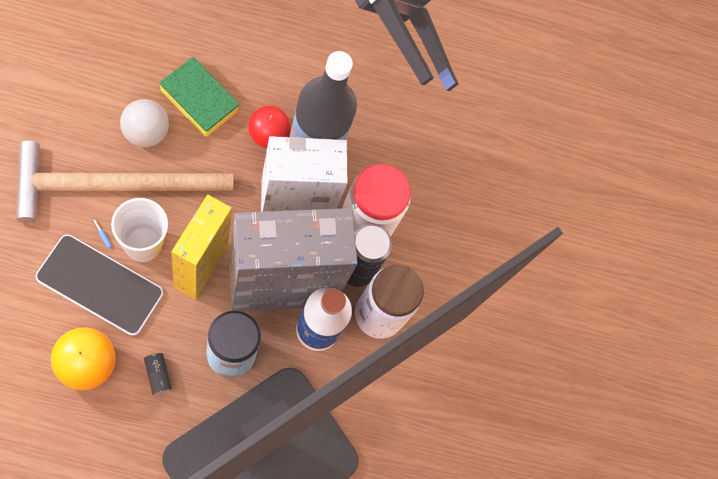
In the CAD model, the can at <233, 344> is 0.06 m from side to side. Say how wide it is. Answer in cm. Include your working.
Physical size = 6.0 cm (from the question)
No estimate is needed, so the answer is 6.0 cm.
